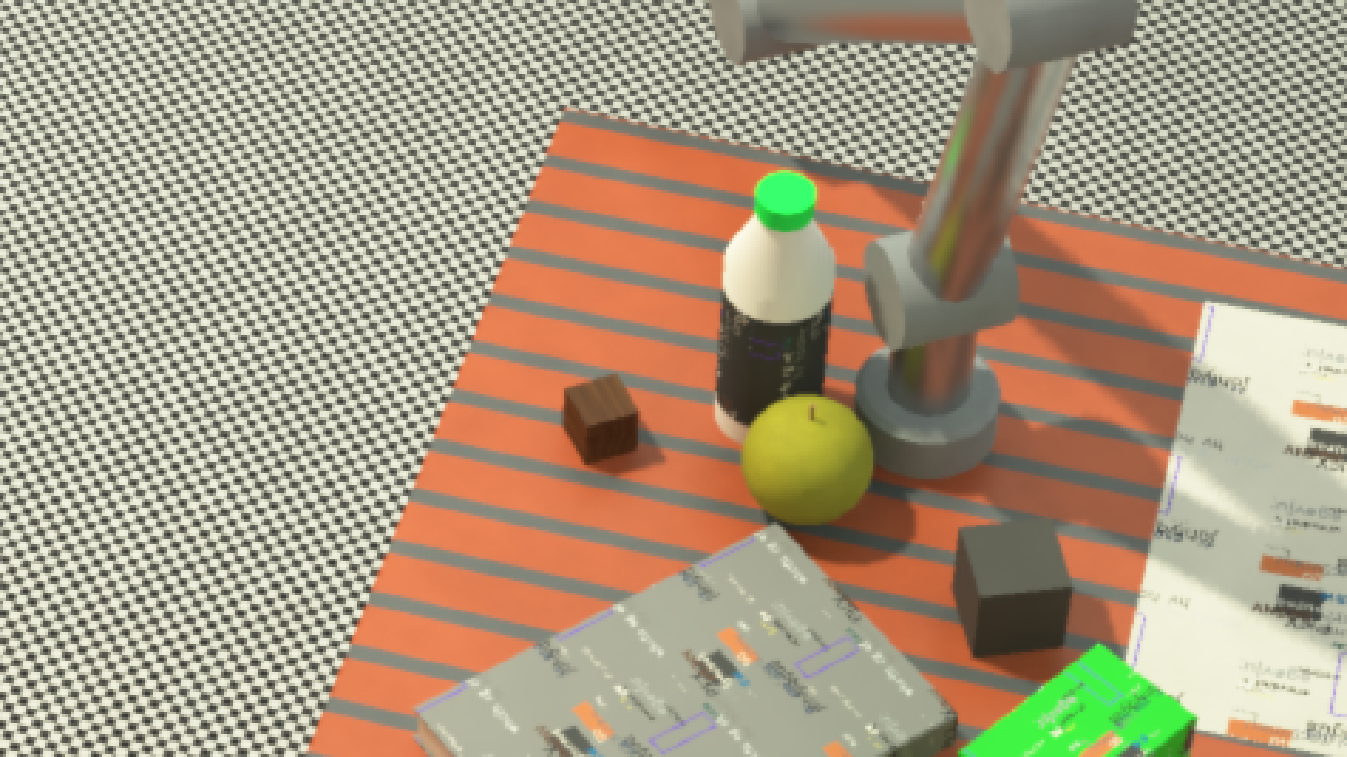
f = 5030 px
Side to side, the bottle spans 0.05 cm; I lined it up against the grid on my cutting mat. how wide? It looks closer to 0.05 metres, so I'd double-check that 0.05 cm.
